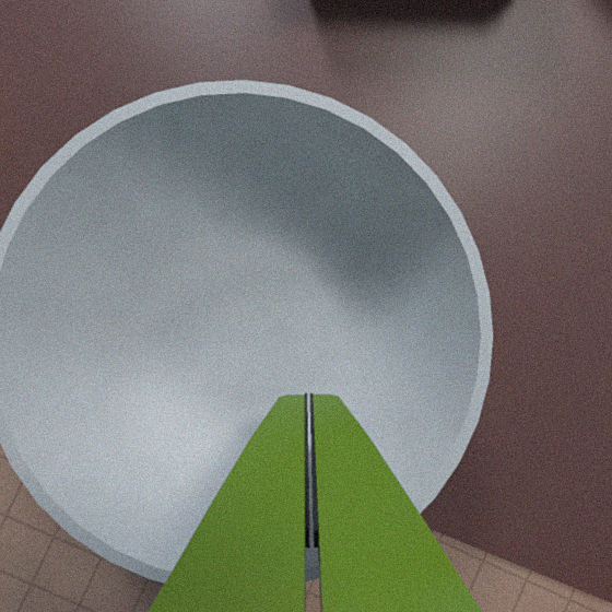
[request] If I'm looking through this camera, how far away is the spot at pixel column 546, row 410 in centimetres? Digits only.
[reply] 11
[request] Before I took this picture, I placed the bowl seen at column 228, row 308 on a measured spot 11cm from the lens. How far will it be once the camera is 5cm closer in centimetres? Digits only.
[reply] 6
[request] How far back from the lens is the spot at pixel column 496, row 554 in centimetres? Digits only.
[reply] 12
